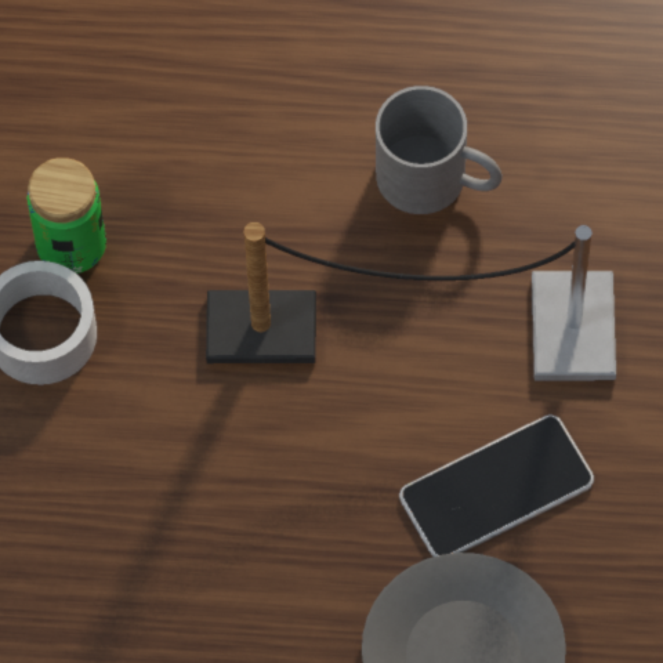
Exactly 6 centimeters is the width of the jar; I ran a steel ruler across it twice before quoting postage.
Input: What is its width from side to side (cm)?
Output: 6 centimeters
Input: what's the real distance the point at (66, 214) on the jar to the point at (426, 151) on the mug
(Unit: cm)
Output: 35 centimeters
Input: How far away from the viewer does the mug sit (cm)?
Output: 338 centimeters
